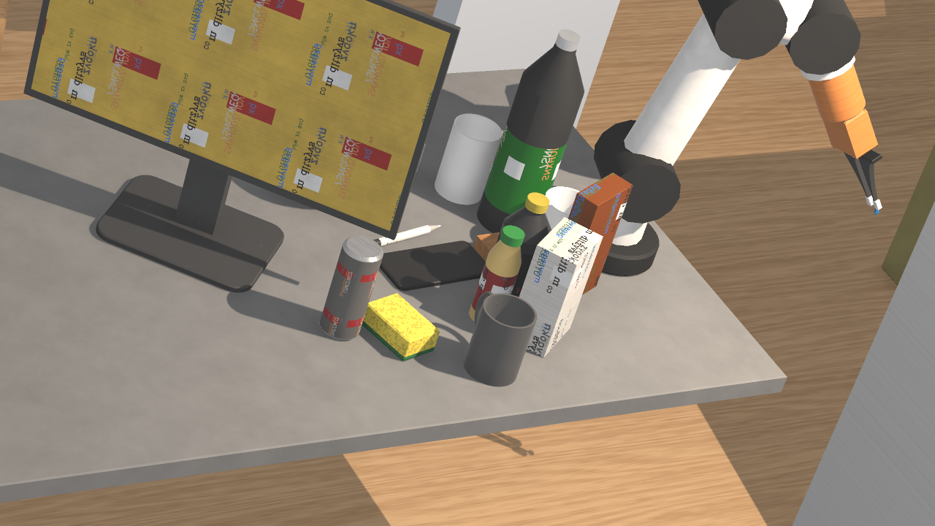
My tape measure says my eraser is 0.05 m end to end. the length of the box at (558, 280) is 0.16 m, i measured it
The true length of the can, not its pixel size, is 0.12 m.
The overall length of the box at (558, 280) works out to 0.16 m.
